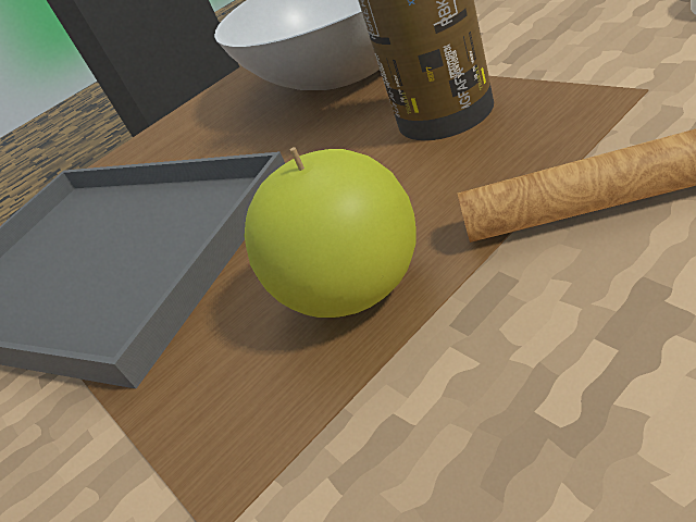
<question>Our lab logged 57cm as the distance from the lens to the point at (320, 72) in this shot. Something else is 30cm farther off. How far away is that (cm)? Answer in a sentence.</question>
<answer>It works out to 87cm.</answer>
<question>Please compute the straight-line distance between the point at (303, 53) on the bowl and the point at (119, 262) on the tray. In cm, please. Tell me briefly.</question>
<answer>Straight line: 25cm.</answer>
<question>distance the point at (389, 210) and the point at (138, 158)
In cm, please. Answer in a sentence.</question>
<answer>It comes to 44cm.</answer>
